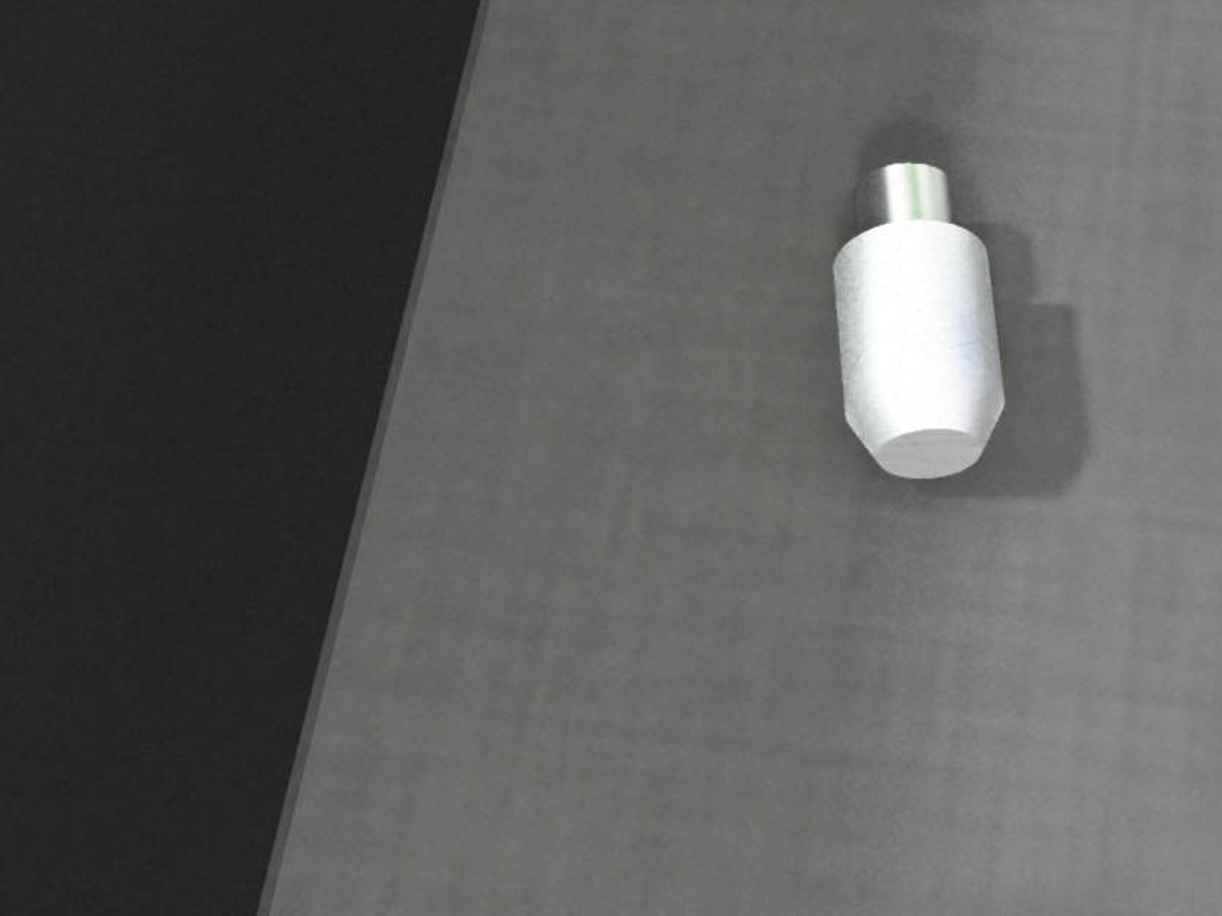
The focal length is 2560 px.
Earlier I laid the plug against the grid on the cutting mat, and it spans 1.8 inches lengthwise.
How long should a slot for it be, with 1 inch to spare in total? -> 2.8 inches.
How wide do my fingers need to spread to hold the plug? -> ~0.8 inches.
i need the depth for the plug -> ~13.5 inches.
